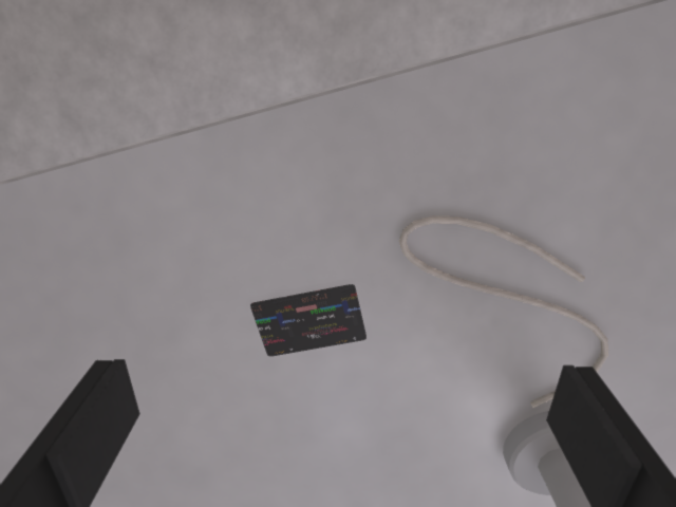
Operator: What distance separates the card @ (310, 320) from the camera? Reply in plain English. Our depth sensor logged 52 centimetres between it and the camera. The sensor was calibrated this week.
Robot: The distance from the camera to the card @ (310, 320) is 52 centimetres.
